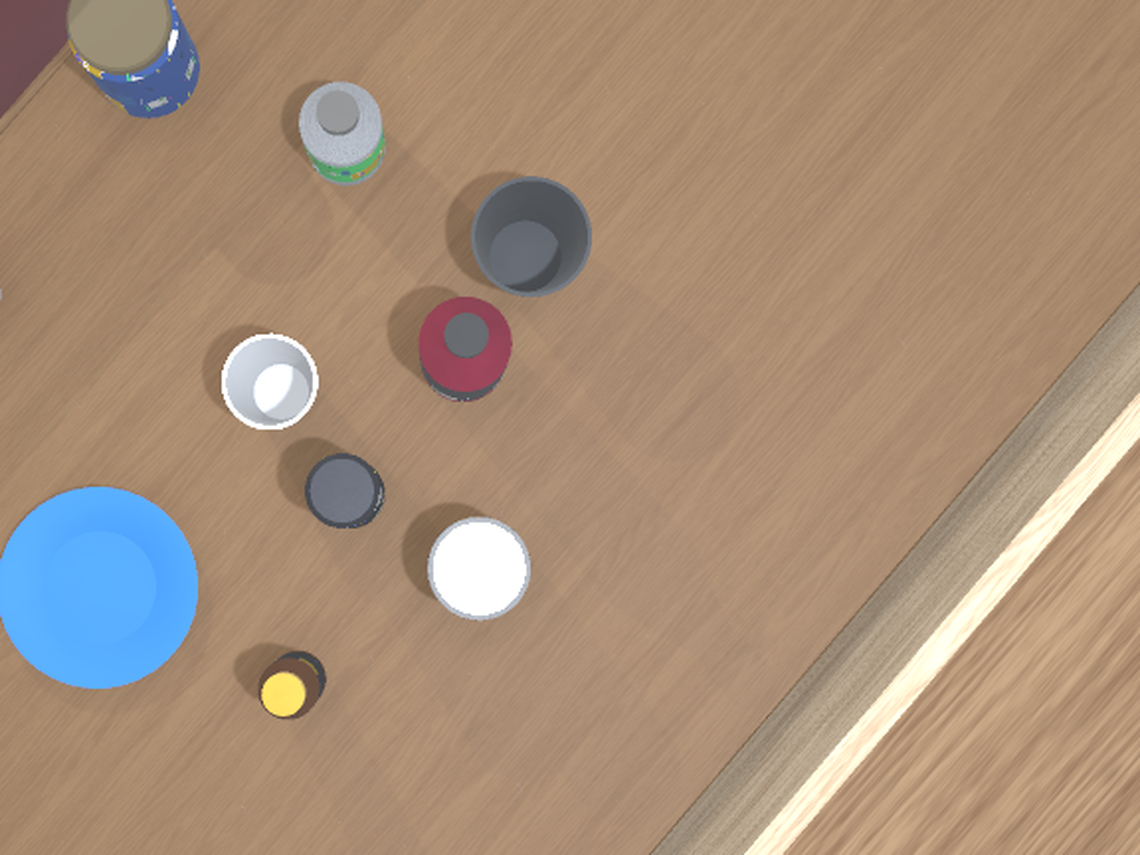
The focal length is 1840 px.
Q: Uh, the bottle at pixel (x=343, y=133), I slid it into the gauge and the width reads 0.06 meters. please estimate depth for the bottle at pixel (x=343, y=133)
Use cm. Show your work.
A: Real size ≈ 6.0 cm (as stated)
Opposite edges: (304, 146), (381, 120)
Size in the image = sqrt((381 - 304)^2 + (146 - 120)^2) = 81 px
Distance from the camera = focal length * real size / size in the image = 1840 * 6.0 / 81 = 136.3 cm
